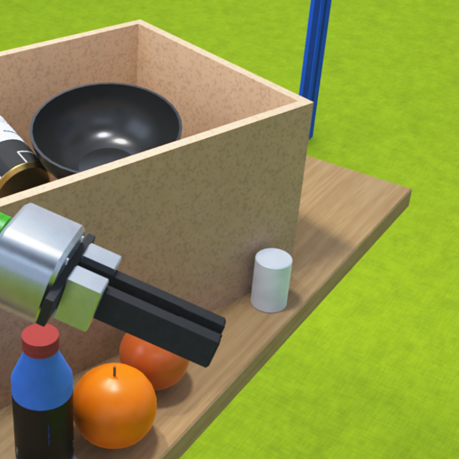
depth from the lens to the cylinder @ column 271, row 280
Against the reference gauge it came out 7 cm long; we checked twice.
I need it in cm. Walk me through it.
Real size = 7.0 cm, as given
Edge pixels: (267, 312), (275, 248)
Size in the image = sqrt((275 - 267)^2 + (312 - 248)^2) = 64 px
Focal length ≈ 930 px
Depth = focal length * real size / size in the image = 930 * 7.0 / 64 = 101.7 cm
